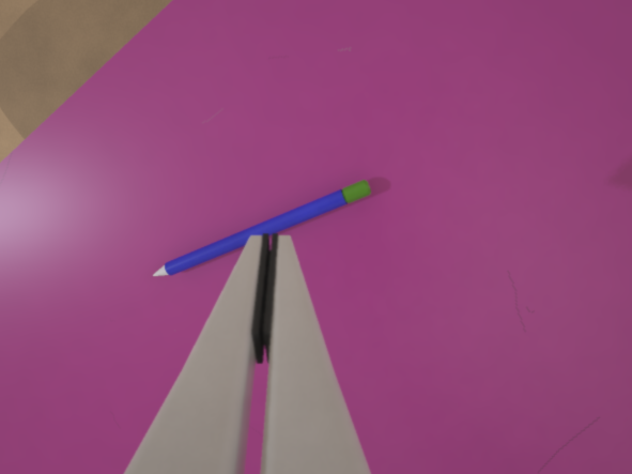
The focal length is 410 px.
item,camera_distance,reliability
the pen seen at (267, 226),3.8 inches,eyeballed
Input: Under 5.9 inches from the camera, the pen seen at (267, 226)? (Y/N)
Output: N
